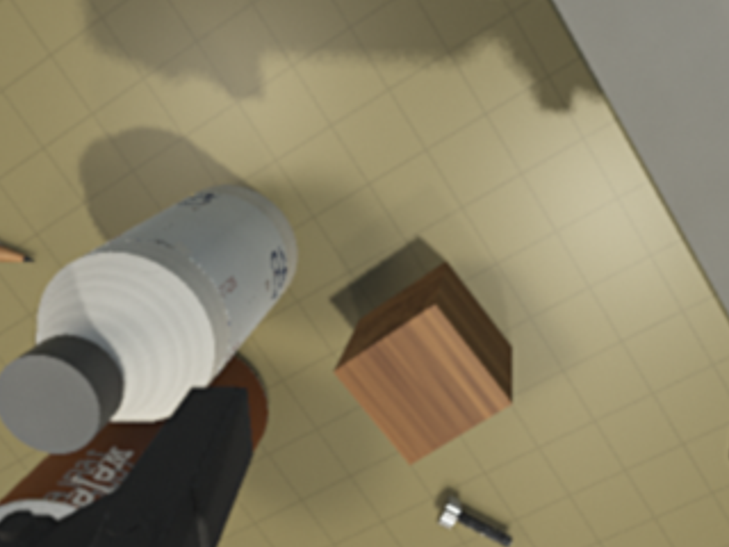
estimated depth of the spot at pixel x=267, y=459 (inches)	14.5
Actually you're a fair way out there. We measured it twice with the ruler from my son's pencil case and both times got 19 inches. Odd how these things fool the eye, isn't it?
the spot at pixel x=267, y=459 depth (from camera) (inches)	19
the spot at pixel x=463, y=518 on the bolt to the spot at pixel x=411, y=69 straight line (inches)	10.9
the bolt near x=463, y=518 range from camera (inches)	18
